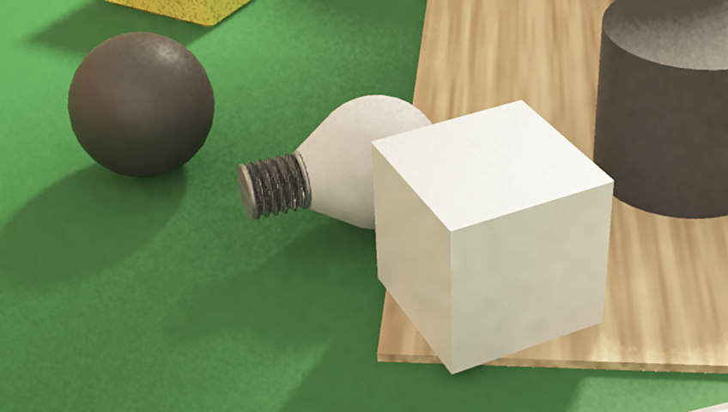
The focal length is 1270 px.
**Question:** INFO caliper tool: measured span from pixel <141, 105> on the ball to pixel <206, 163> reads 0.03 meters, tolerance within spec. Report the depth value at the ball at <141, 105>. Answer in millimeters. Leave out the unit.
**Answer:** 273

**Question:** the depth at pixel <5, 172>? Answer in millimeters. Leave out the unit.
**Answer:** 300

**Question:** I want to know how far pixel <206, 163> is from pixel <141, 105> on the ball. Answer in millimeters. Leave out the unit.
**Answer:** 30

